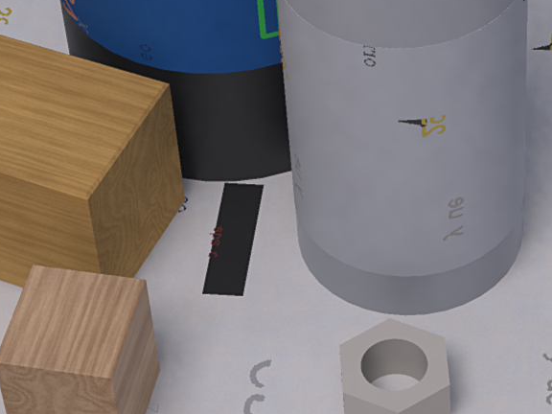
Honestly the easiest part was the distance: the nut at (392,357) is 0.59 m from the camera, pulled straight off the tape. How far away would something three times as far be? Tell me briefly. It works out to 1.77 m.
